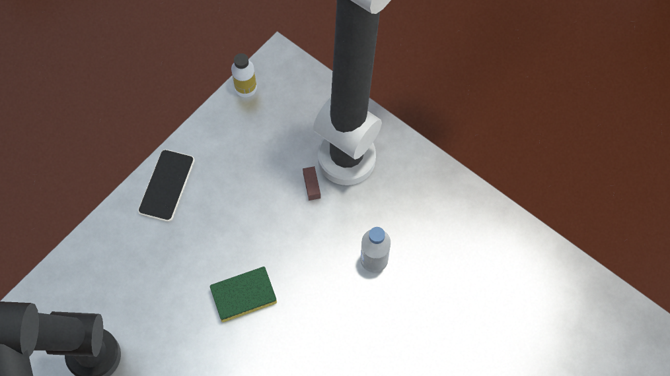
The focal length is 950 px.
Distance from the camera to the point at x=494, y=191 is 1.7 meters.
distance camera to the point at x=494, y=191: 1.7 meters
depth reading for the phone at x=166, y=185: 1.7 meters
